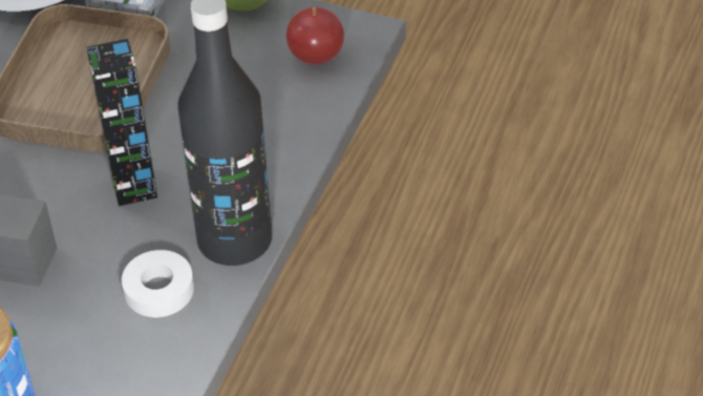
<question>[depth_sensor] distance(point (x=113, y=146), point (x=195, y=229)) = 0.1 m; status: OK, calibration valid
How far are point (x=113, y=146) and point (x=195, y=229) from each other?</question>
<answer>0.1 m</answer>
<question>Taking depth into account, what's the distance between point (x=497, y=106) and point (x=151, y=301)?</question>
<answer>1.13 m</answer>
